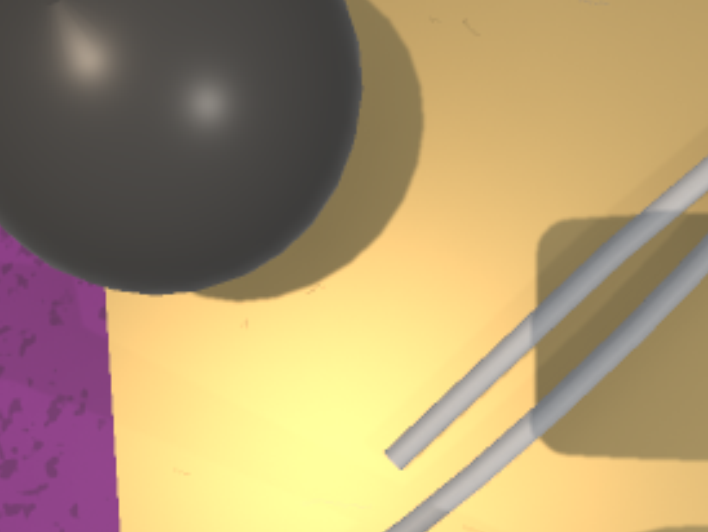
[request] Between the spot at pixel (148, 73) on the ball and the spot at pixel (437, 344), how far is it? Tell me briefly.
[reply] 7.3 cm
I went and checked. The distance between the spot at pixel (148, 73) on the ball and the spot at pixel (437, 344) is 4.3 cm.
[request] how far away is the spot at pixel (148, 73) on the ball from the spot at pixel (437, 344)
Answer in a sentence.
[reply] The answer is 4.3 cm.
